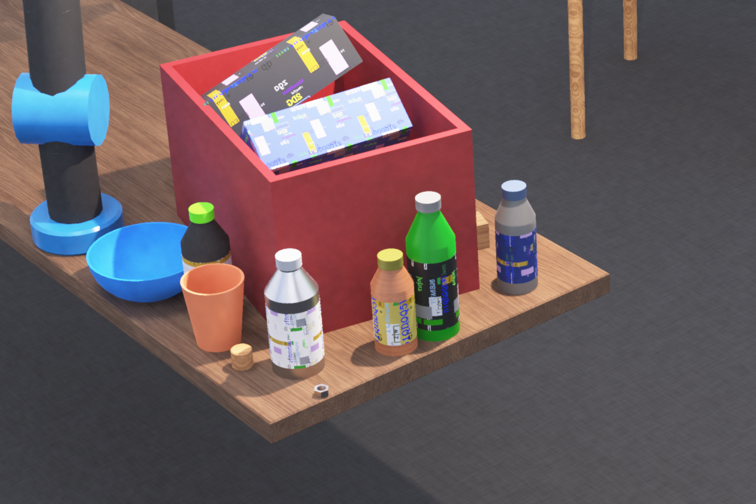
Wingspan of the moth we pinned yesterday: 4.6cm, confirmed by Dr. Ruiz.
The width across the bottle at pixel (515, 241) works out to 5cm.
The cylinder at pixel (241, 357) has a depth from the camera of 280cm.
